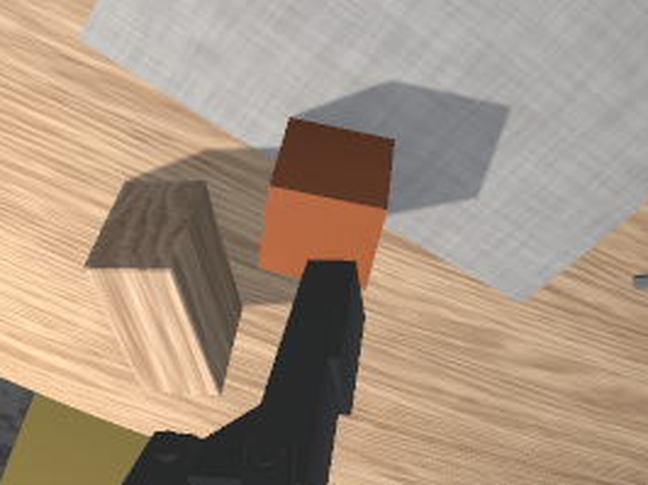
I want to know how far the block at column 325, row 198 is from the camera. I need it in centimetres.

33.9 cm

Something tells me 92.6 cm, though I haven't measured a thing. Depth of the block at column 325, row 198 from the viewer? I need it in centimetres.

33.9 cm

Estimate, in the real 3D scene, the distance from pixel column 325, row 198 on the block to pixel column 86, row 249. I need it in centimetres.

19.1 cm

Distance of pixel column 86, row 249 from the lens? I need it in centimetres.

46.2 cm

